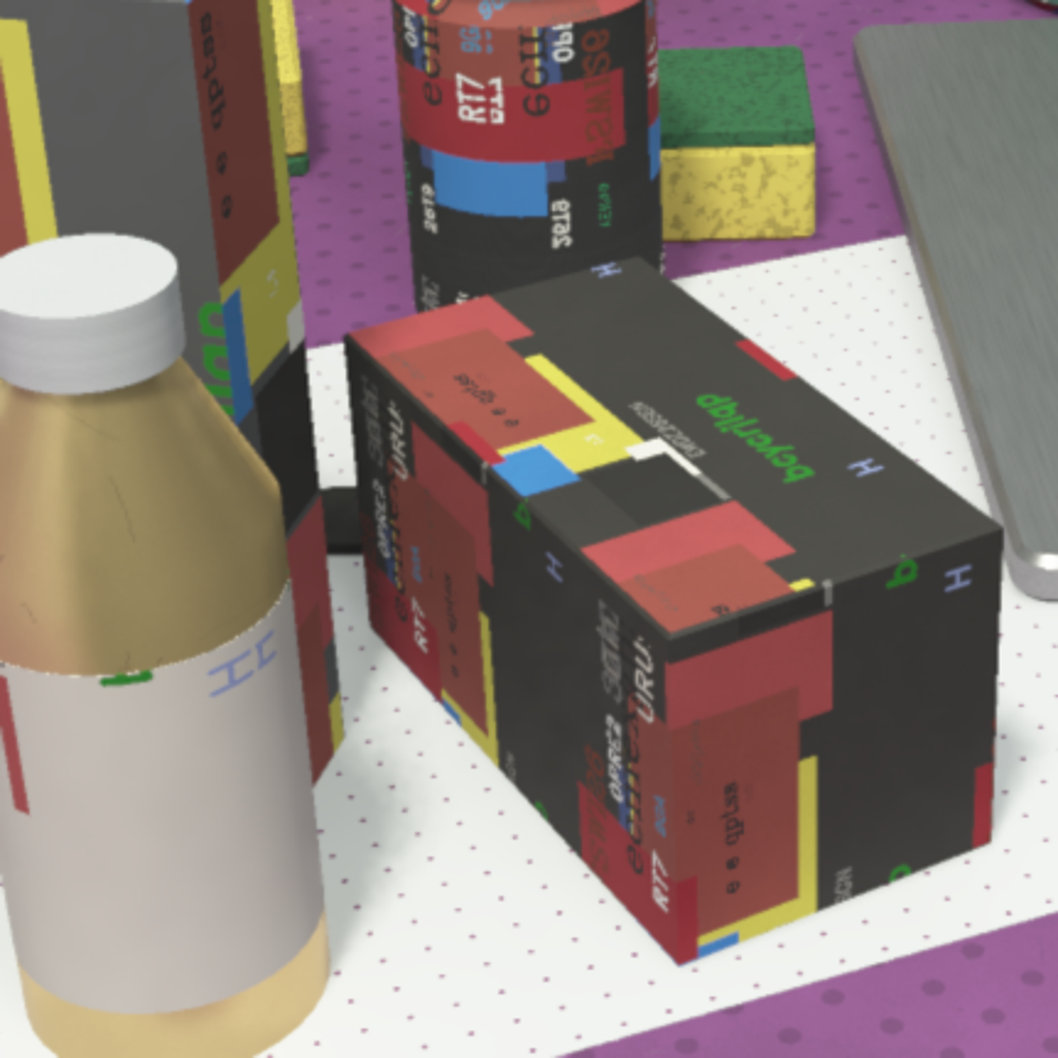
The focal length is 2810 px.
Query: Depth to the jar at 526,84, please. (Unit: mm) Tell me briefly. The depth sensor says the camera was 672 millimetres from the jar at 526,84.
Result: 672 mm, as you mentioned.
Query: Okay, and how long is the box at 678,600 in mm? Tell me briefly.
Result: It's 153 mm long.
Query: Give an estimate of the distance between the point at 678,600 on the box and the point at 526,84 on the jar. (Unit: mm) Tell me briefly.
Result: Straight line: 226 mm.
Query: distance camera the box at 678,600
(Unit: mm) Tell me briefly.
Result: The depth is 482 mm.
